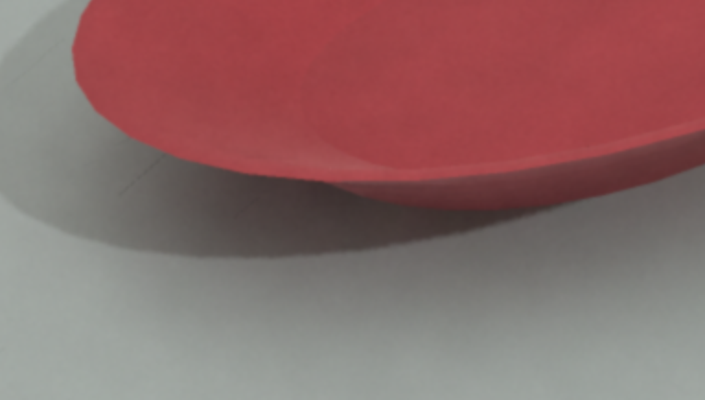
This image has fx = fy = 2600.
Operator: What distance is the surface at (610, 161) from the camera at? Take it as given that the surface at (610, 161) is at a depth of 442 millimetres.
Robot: 442 millimetres
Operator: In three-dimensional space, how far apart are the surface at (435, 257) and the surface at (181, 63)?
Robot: 82 millimetres
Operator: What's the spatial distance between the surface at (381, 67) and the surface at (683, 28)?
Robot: 61 millimetres
